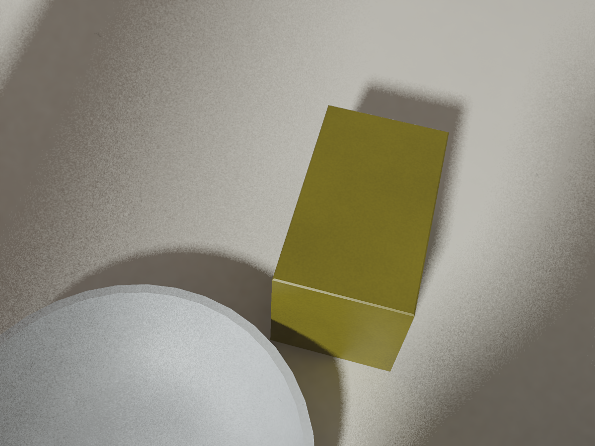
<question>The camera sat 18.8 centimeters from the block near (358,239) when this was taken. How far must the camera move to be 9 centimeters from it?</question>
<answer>Going by the figure you gave, it's 9.8 centimeters.</answer>
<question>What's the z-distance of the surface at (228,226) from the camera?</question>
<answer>23.6 centimeters.</answer>
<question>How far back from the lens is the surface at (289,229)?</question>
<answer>That's 18.9 centimeters.</answer>
